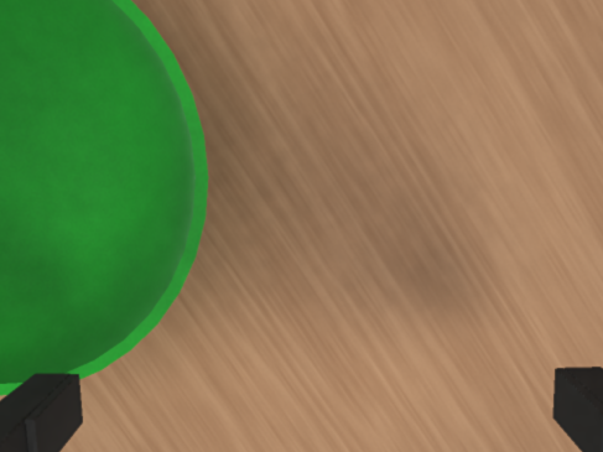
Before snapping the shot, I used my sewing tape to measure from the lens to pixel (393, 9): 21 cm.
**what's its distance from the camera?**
21 cm

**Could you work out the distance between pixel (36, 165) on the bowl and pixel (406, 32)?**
14.7 cm

